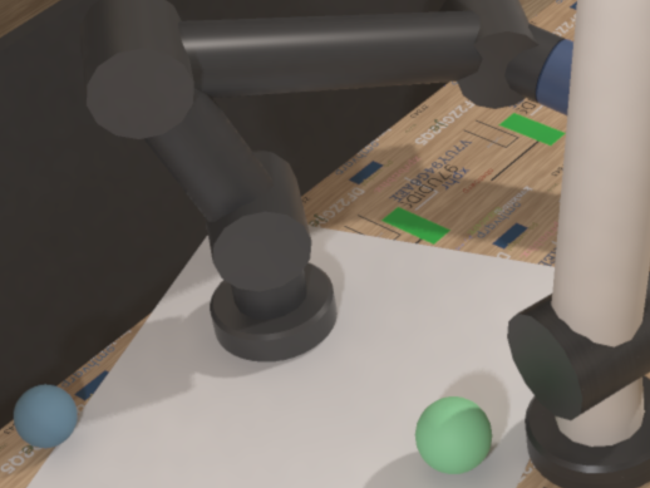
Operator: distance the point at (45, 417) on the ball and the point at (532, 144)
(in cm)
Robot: 61 centimeters
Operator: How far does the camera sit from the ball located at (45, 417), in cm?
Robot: 176 centimeters
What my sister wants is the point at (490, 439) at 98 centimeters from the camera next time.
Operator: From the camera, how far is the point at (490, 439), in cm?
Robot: 167 centimeters
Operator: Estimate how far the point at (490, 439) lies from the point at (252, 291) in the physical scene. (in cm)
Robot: 28 centimeters
